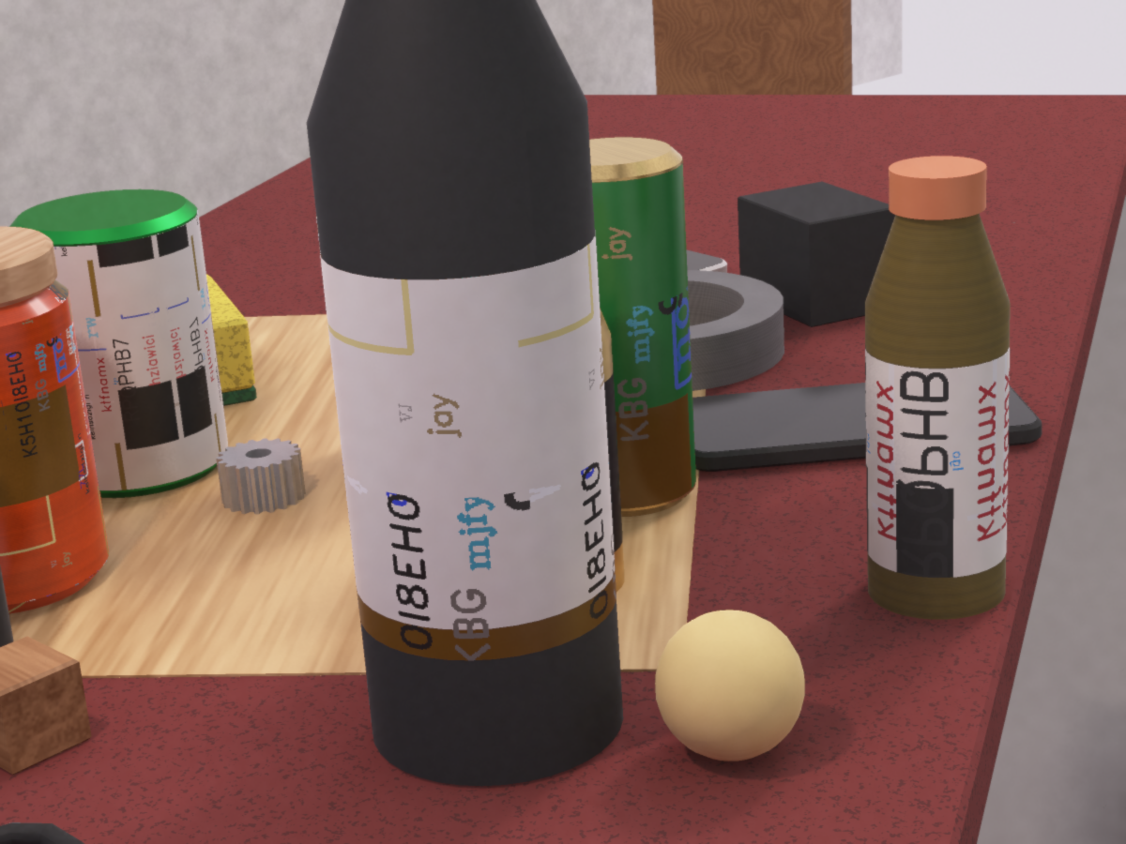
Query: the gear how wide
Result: 3.2 centimetres.
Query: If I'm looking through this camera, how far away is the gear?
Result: 76.2 centimetres.
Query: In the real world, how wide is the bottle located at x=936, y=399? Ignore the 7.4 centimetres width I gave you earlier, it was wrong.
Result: 4.5 centimetres.
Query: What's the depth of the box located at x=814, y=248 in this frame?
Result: 93.1 centimetres.
